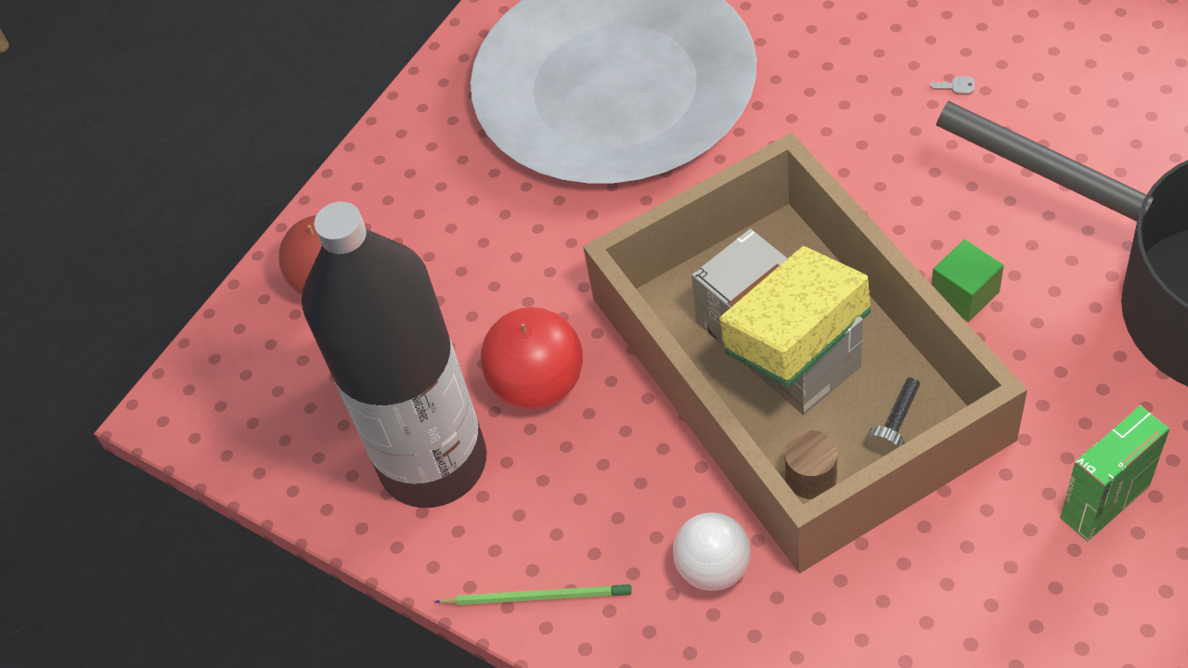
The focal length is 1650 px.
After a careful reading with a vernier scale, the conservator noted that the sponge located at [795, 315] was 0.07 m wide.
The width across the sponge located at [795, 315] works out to 0.07 m.
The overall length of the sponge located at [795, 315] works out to 0.1 m.
